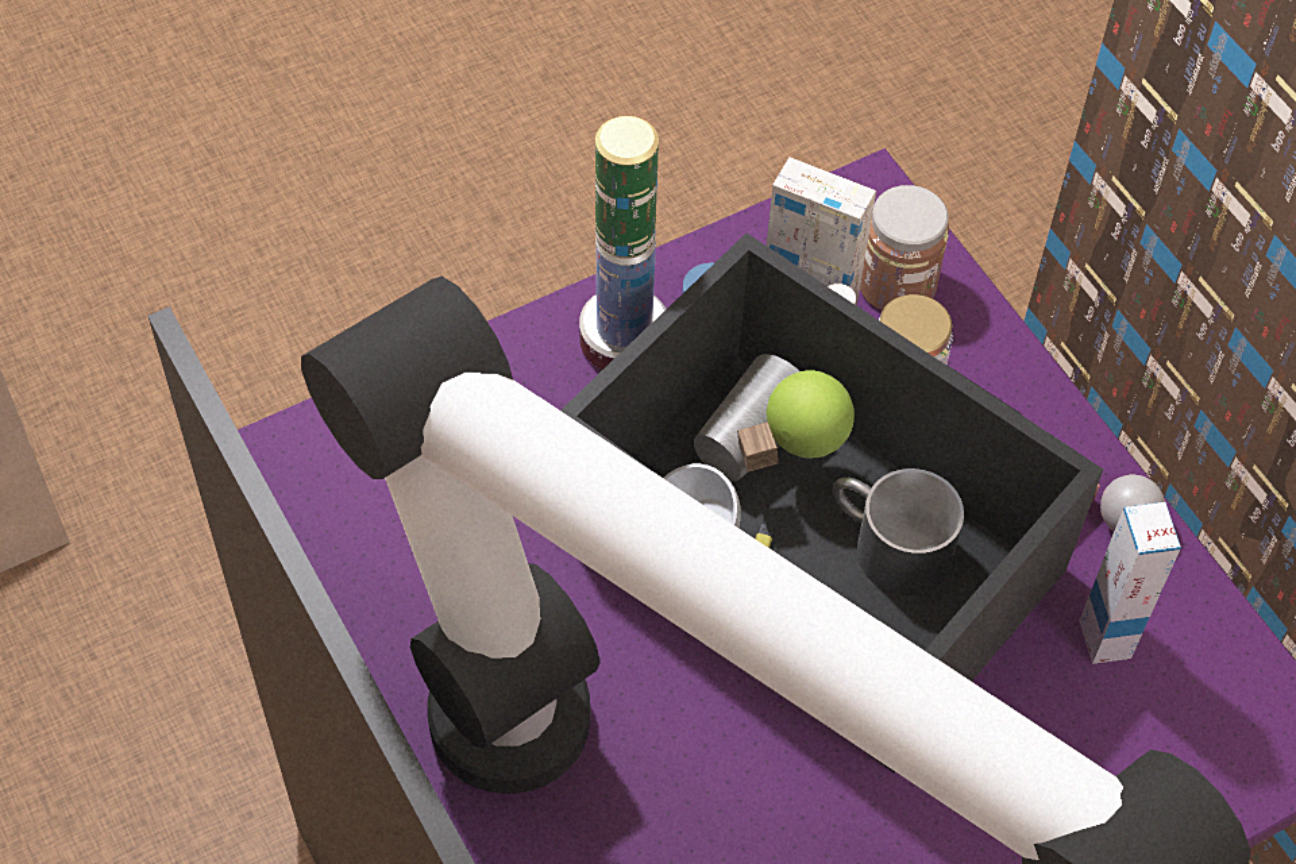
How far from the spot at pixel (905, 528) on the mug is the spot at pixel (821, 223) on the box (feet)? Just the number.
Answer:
0.9
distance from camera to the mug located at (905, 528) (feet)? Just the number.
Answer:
6.4
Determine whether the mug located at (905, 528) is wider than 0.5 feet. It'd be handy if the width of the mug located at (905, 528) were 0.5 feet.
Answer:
no
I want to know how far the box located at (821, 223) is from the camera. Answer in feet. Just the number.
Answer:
6.5
